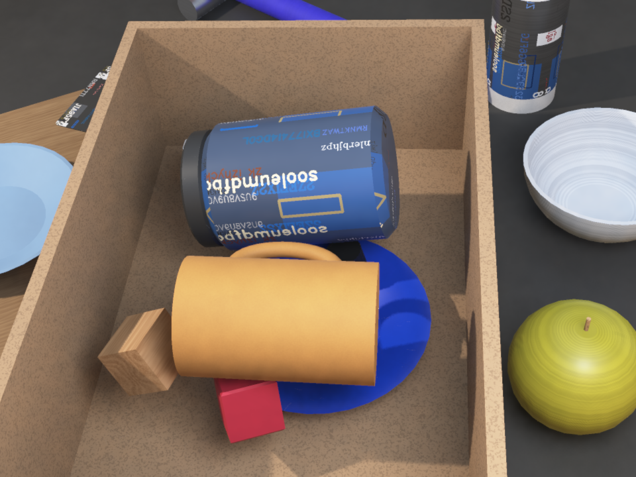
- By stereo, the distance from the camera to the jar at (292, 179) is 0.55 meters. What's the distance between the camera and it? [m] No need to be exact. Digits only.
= 0.55
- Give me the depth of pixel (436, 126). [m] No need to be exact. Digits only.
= 0.69
